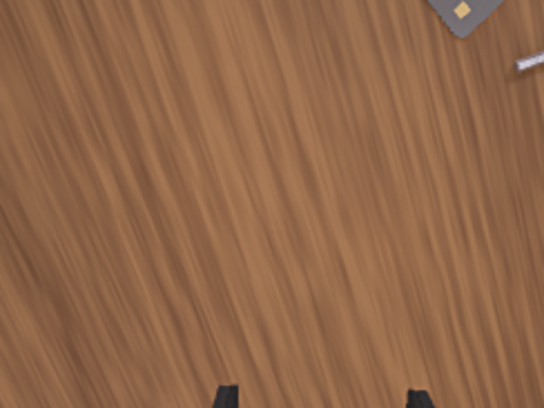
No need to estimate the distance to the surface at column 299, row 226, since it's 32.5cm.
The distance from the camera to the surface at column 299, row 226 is 32.5cm.
